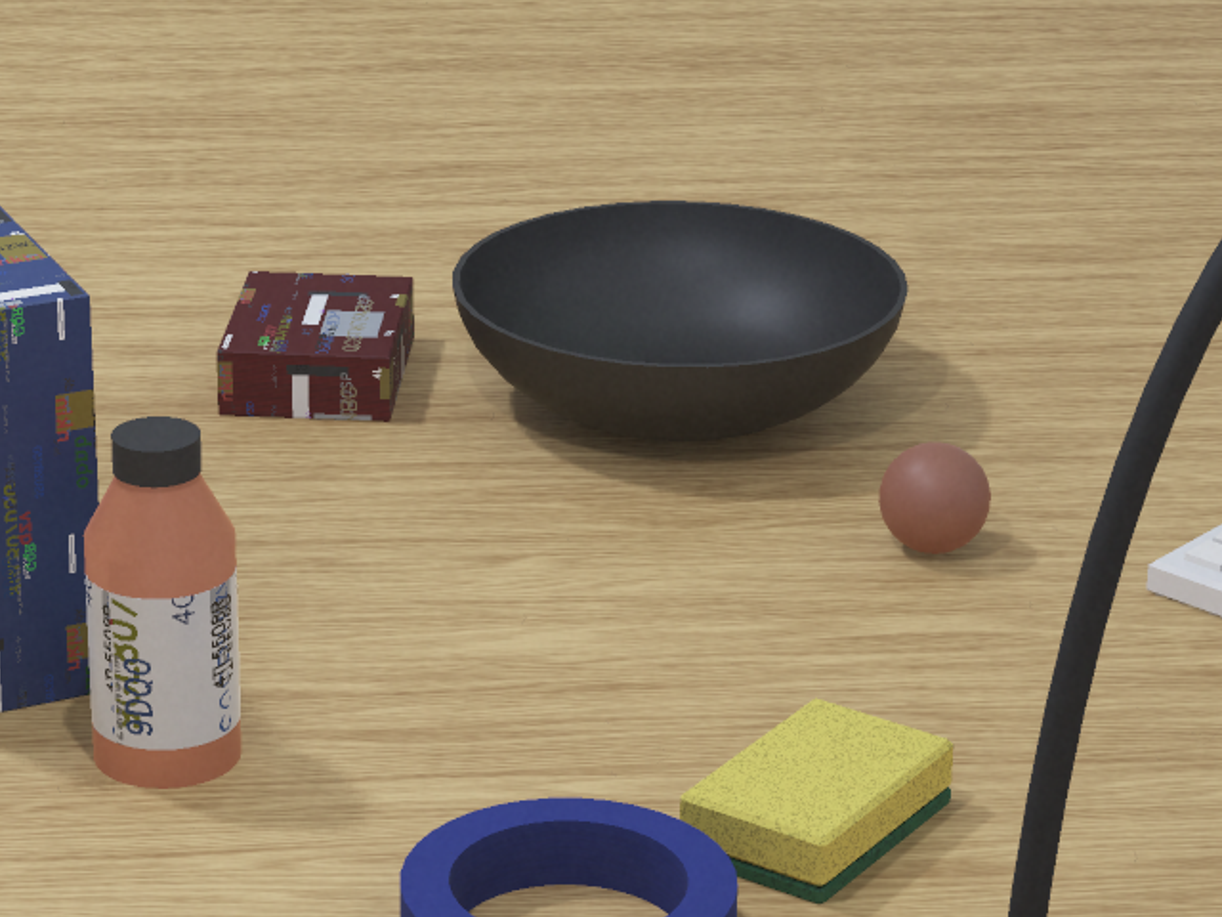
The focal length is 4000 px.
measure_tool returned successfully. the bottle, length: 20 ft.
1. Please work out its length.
That 20 ft doesn't fit this picture. I'd estimate 0.4 ft.
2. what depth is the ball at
5 ft.
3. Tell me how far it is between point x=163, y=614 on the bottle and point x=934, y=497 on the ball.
1.1 ft.
